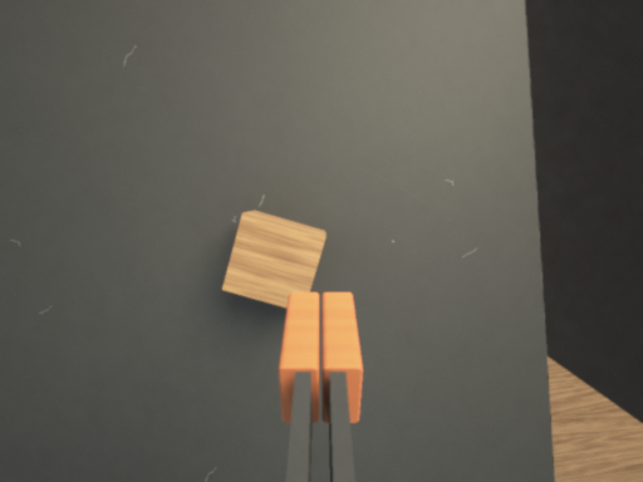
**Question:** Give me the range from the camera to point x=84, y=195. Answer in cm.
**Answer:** 26.2 cm

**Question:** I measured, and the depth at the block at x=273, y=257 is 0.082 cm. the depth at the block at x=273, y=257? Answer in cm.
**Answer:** That 0.082 cm doesn't fit this picture. I'd estimate 22.5 cm.

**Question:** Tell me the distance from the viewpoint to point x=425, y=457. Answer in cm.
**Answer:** 28.7 cm

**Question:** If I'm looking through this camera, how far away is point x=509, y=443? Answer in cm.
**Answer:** 28.6 cm

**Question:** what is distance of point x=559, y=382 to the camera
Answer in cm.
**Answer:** 126.6 cm

